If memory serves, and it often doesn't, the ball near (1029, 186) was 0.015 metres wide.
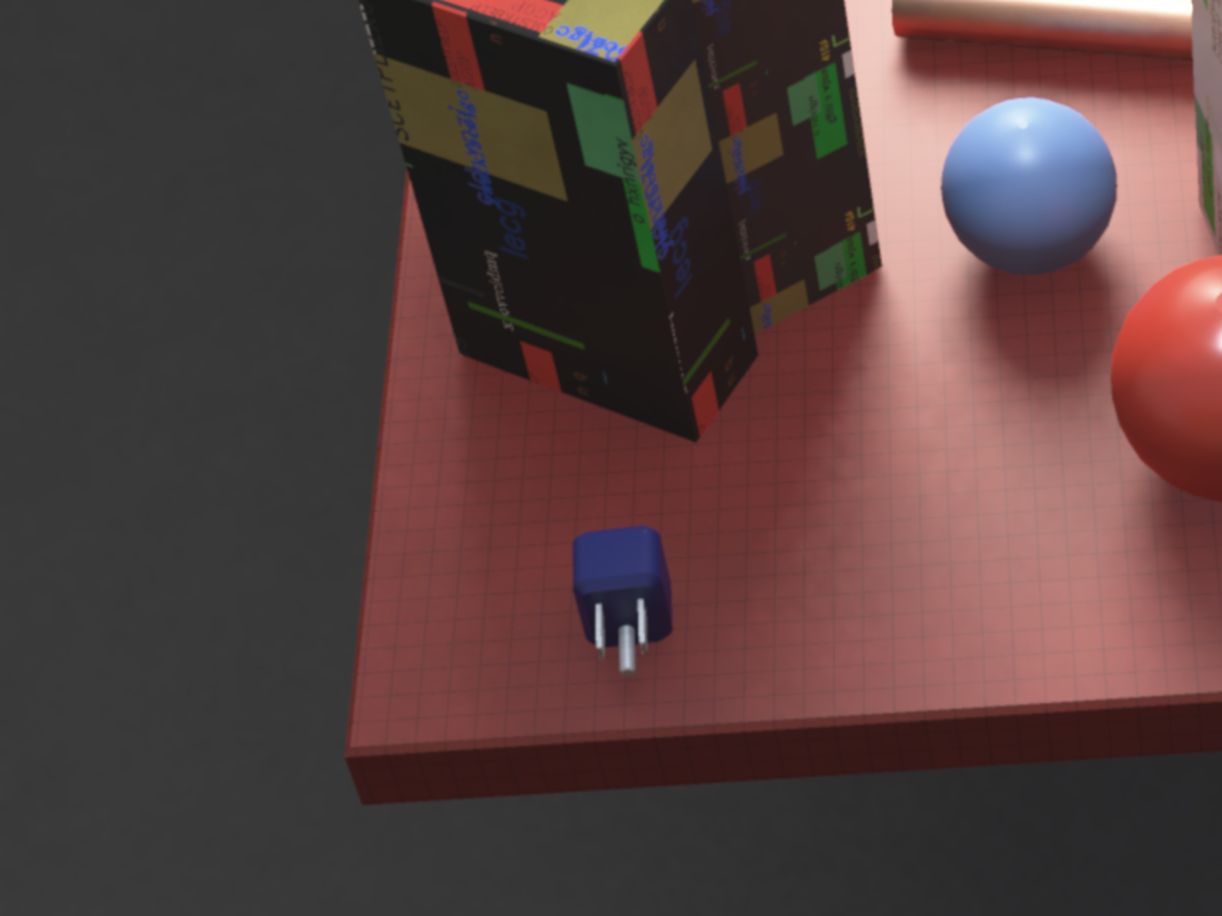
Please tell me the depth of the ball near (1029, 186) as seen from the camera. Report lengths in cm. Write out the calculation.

True size ~ 5.6 cm
Edges: (941, 186), (1116, 186)
Apparent size = 1116 - 941 = 175 px
Focal length ~ 3520 px
Distance = focal length * true size / apparent size = 3520 * 5.6 / 175 = 112.6 cm
